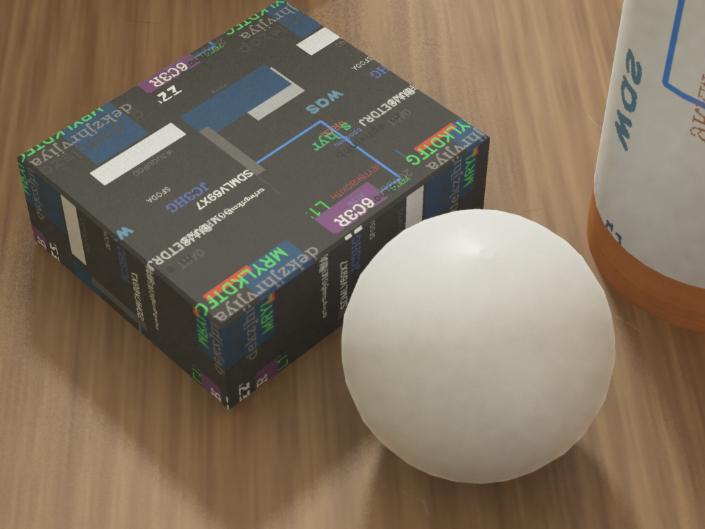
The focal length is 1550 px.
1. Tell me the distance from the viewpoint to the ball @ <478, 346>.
roughly 29.6 centimeters
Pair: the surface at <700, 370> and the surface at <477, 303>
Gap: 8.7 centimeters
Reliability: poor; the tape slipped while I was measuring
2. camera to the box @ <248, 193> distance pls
roughly 35.1 centimeters
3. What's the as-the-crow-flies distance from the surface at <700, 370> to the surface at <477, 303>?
roughly 8.3 centimeters
